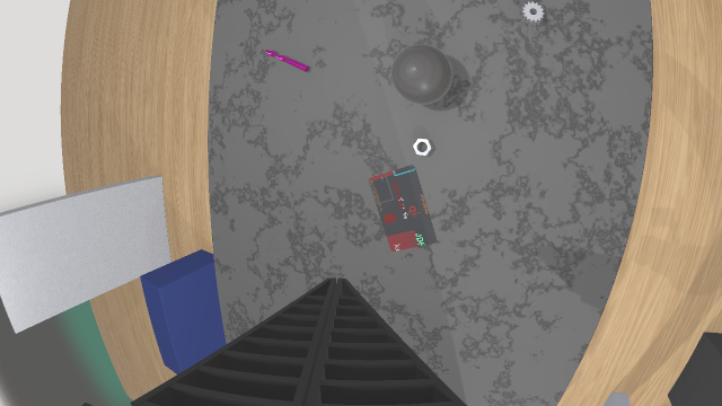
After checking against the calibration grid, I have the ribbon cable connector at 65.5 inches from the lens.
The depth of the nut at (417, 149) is 12.6 inches.
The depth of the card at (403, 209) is 13.6 inches.
